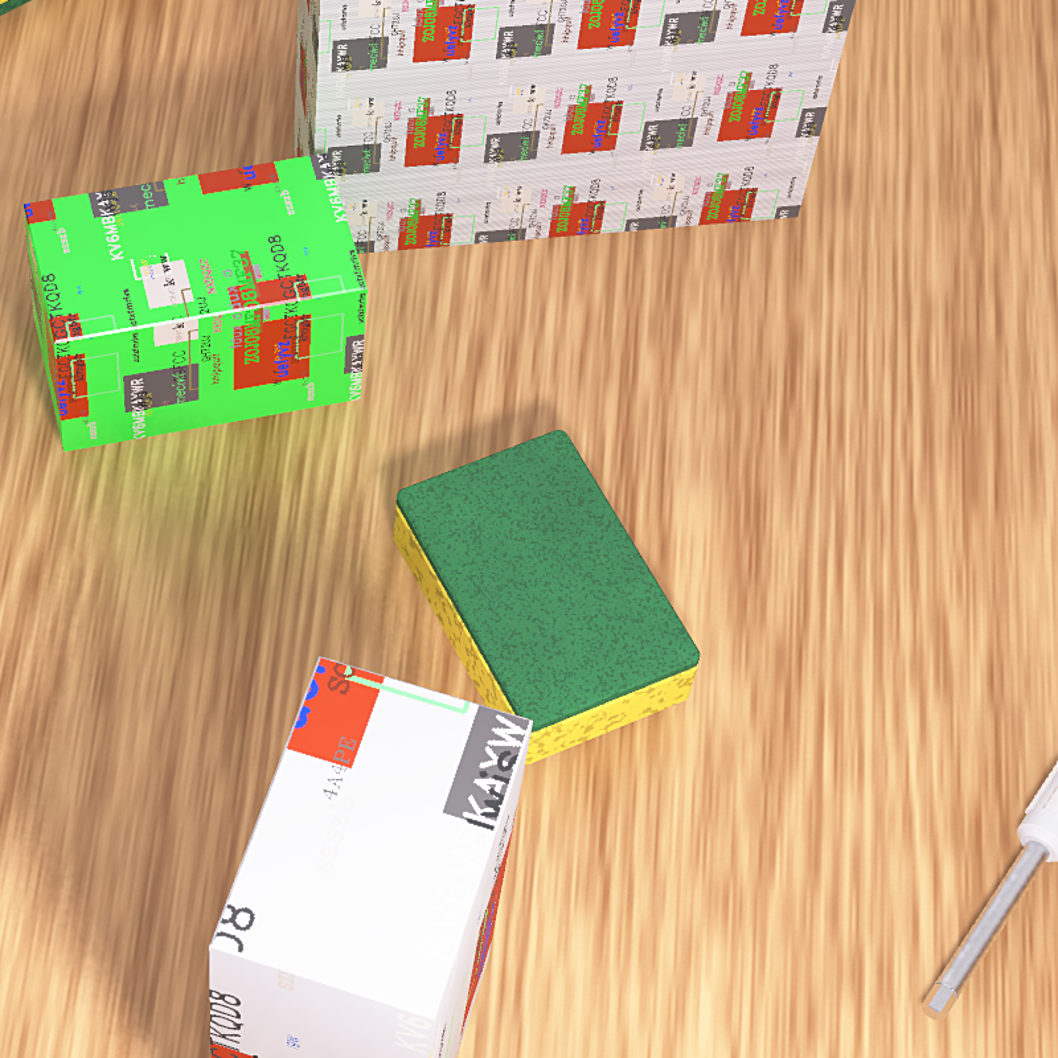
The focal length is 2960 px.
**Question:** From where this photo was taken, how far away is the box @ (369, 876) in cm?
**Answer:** The camera is 83.8 cm from the box @ (369, 876).

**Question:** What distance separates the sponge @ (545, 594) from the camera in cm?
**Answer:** The sponge @ (545, 594) sits about 105.2 cm away.

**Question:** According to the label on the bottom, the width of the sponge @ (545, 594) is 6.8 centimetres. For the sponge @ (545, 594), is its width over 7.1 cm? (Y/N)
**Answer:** N

